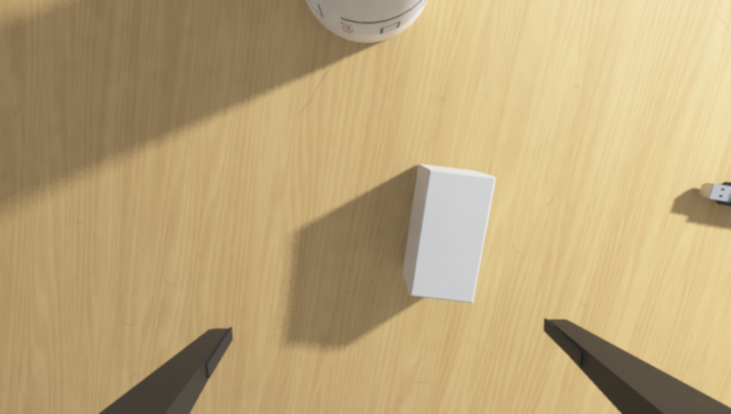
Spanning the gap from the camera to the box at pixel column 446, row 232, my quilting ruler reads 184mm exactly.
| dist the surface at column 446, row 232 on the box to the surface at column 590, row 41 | 126mm |
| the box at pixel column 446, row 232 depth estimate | 184mm |
